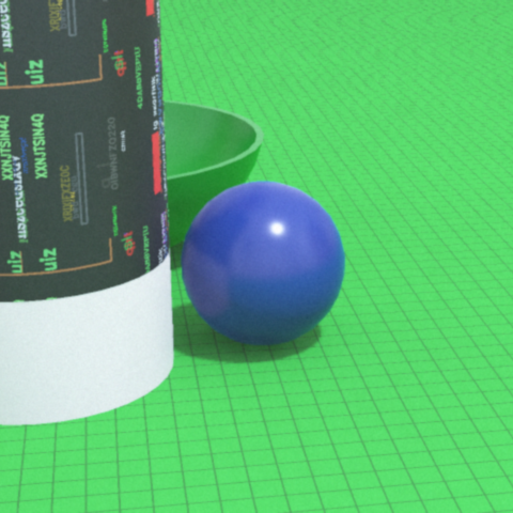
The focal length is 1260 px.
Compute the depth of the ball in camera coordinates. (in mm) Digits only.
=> 409
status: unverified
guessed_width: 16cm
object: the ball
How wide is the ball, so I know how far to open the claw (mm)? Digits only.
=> 55
